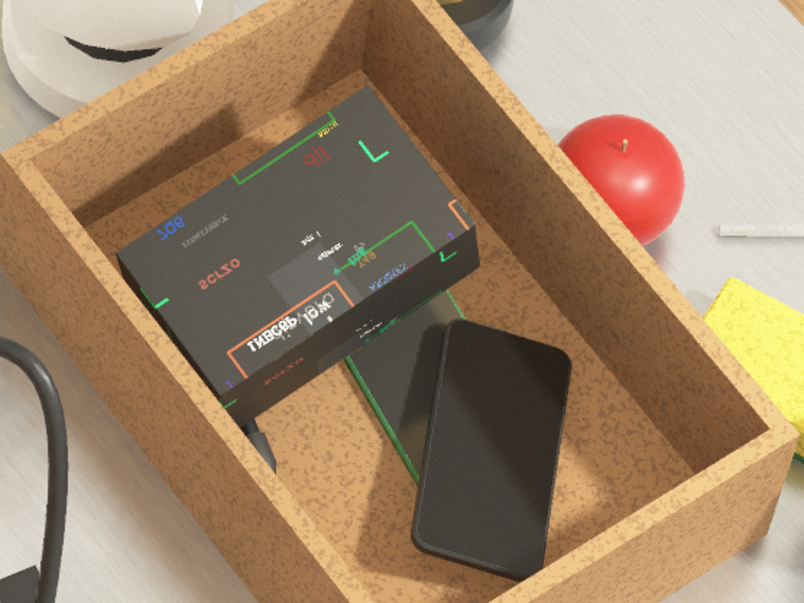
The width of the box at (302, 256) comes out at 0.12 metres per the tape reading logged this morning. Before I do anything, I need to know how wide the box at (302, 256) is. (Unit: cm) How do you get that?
Physical size ≈ 12.0 cm (given)
So the width is 12.0 cm.
